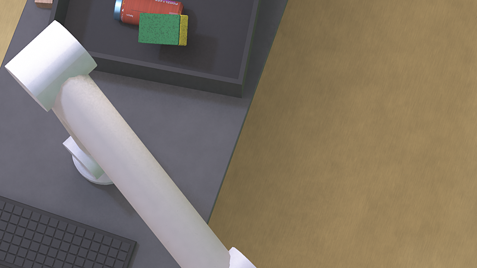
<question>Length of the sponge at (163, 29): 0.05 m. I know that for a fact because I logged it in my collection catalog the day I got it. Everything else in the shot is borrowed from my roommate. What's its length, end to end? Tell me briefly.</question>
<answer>0.05 m.</answer>
